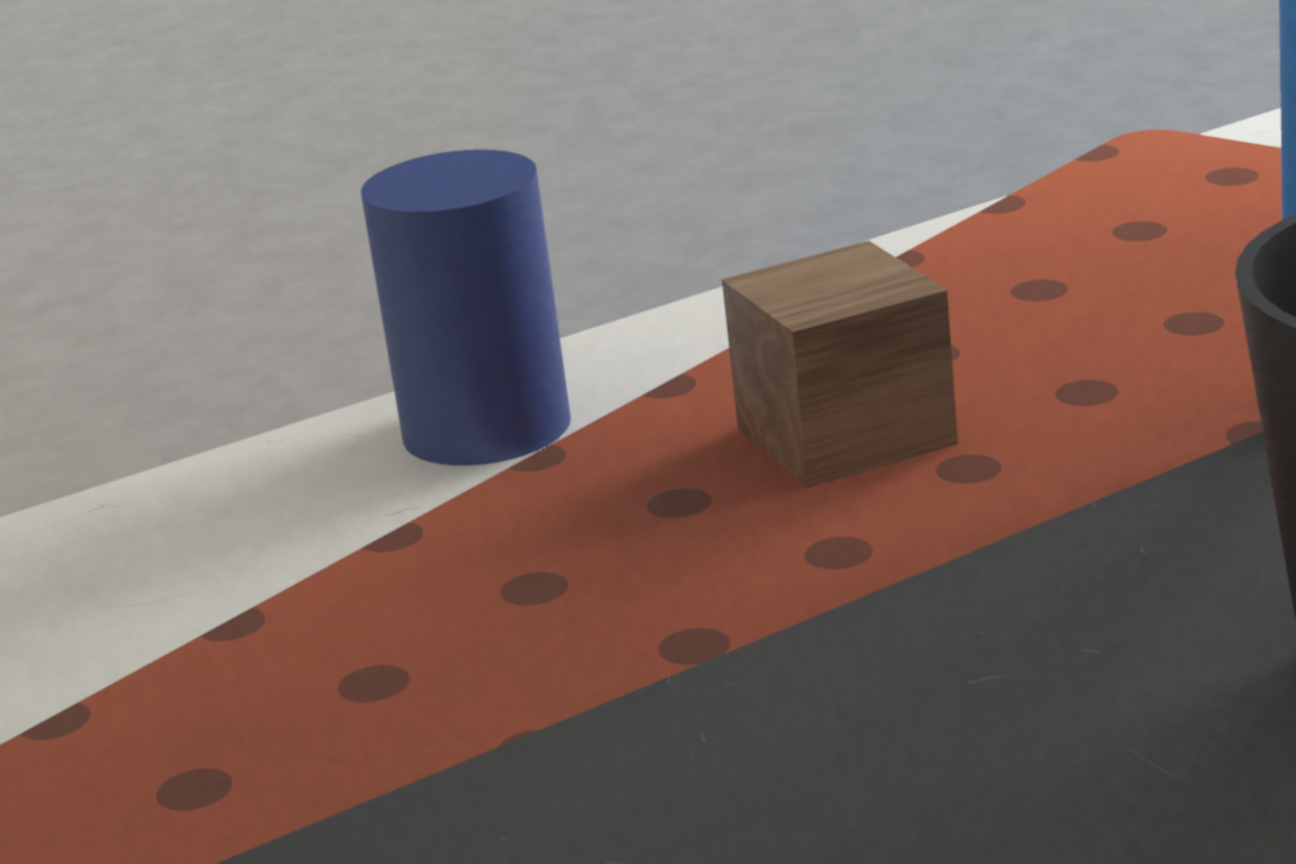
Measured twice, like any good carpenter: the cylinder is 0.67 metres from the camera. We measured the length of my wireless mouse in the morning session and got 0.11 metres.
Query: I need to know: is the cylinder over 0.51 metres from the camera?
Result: yes
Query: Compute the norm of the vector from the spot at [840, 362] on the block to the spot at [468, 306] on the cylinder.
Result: 0.098 metres
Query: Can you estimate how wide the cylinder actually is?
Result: 0.045 metres
